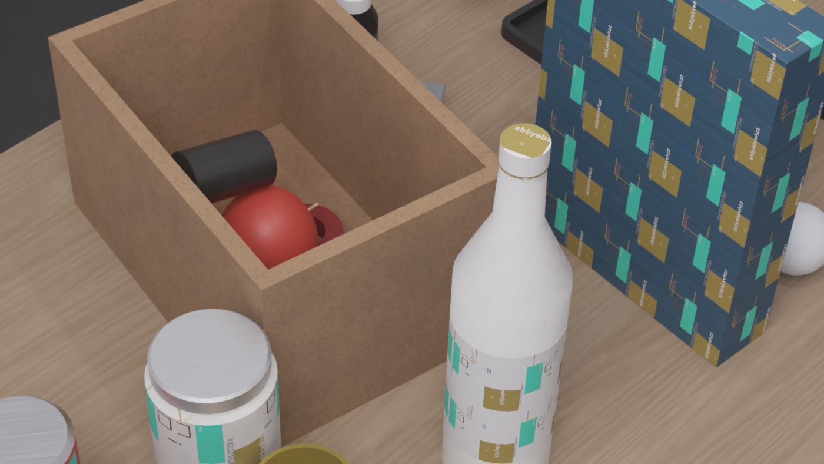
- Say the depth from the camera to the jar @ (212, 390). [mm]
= 1081
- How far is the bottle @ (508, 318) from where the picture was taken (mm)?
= 1069
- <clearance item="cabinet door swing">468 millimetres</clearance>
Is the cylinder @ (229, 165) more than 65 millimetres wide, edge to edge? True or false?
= False
